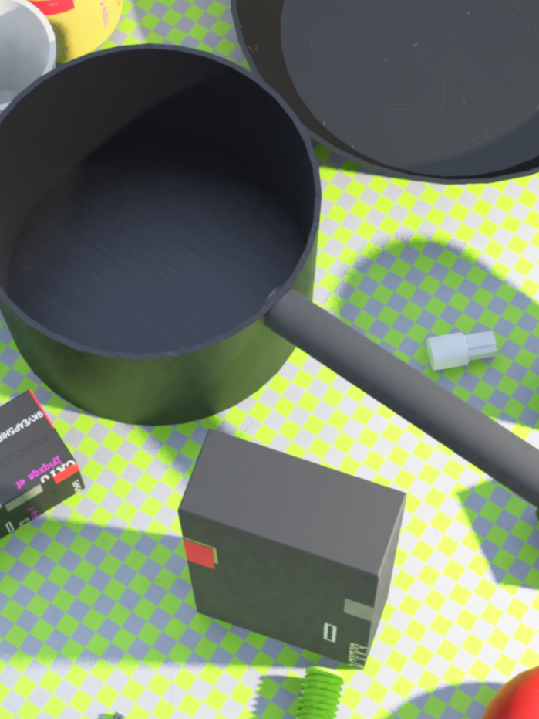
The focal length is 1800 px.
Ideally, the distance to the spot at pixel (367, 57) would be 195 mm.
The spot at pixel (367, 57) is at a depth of 995 mm.
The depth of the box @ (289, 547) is 722 mm.
